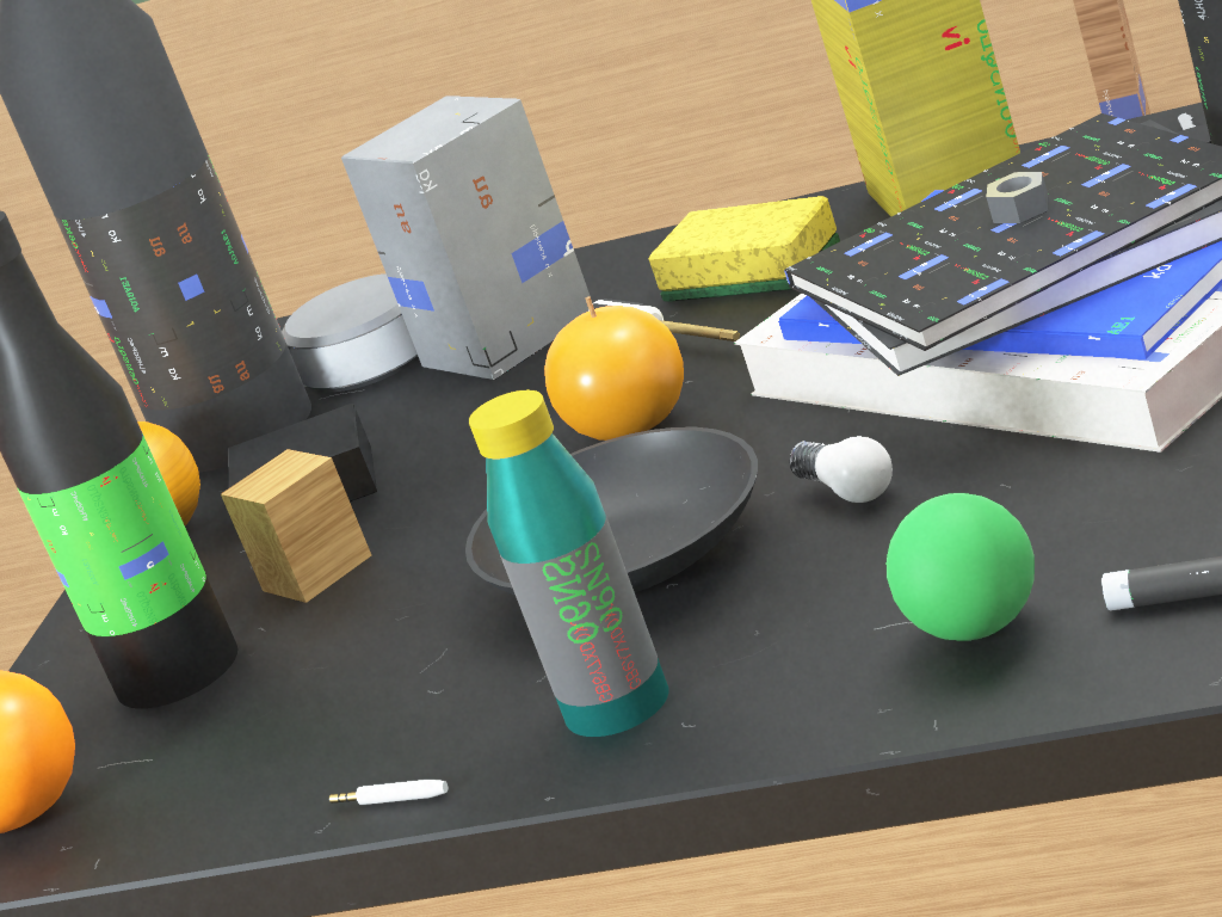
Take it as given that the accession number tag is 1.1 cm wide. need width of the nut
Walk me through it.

Distance ≈ 116.1 cm
Opposite edges: (989, 205), (1046, 190)
Apparent size = sqrt((1046 - 989)^2 + (205 - 190)^2) = 59 px
Focal length ≈ 2540 px
Actual size = distance * apparent size / focal length = 116.1 * 59 / 2540 = 2.7 cm
